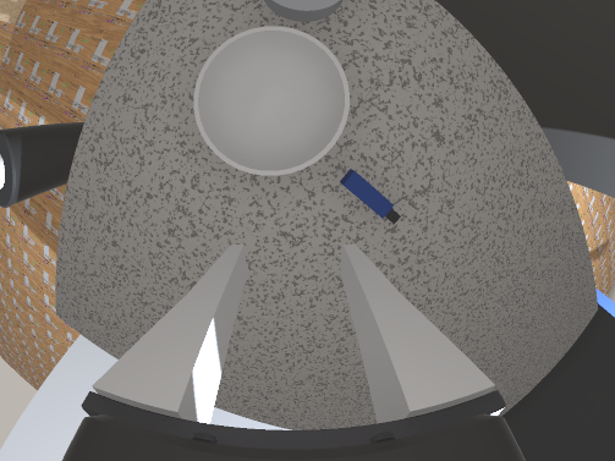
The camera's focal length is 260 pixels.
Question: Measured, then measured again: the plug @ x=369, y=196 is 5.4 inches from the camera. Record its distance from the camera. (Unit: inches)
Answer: 5.4

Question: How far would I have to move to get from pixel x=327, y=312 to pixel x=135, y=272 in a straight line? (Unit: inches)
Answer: 5.5

